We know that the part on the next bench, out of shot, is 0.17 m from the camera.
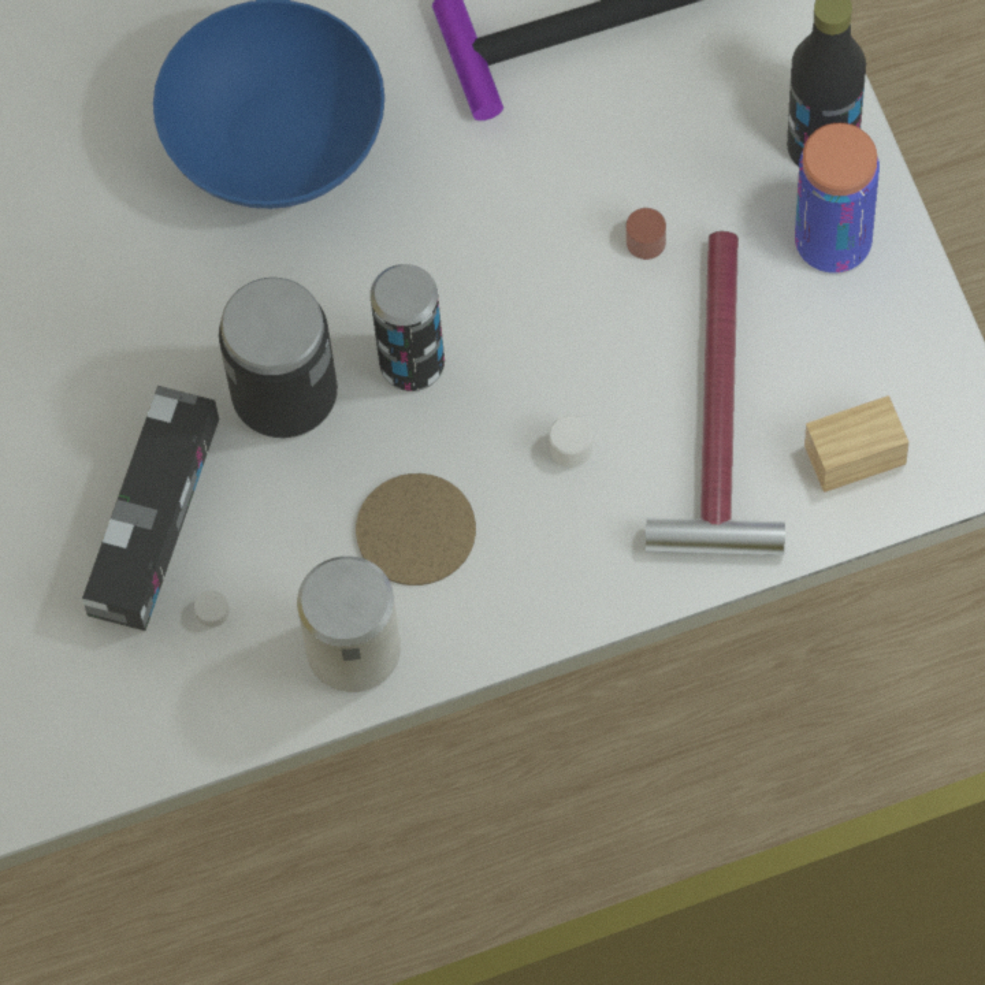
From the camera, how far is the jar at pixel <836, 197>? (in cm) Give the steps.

Real size ≈ 6.2 cm
Edges: (798, 194), (875, 201)
Apparent size = √((875 - 798)² + (201 - 194)²) = 77 px
Focal length ≈ 4500 px
Distance = focal length · real size / apparent size = 4500 · 6.2 / 77 = 362.3 cm
